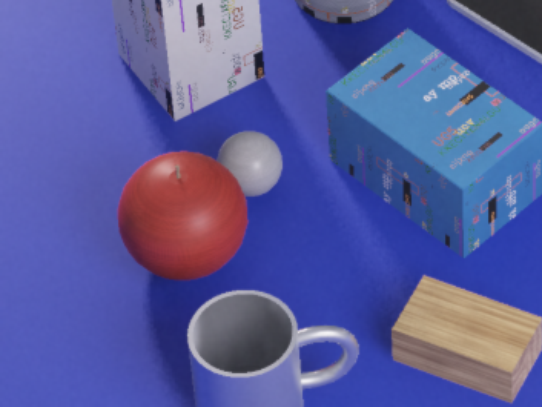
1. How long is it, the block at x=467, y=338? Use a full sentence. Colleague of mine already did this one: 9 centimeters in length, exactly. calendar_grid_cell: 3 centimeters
The longest visible dimension of the block at x=467, y=338 is 9 centimeters.
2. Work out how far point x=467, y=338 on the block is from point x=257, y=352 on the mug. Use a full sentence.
A straight line from point x=467, y=338 on the block to point x=257, y=352 on the mug would be 14 centimeters long.
